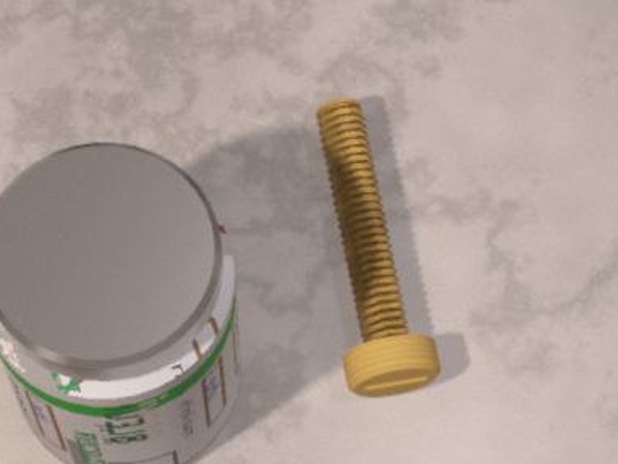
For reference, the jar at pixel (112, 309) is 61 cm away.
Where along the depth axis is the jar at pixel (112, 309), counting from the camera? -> 61 cm
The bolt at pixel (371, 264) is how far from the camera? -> approx. 72.2 cm
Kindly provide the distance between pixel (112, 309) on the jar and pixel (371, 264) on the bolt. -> approx. 13.8 cm
